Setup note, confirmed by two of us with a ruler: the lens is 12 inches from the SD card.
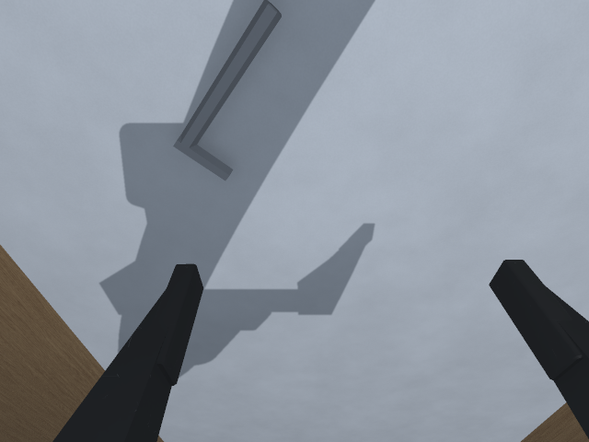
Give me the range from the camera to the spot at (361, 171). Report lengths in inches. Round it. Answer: Approximately 7 inches.
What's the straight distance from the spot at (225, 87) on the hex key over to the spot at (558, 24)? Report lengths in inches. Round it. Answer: 6 inches
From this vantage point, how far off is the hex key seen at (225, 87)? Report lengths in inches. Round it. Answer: It's 5 inches away.
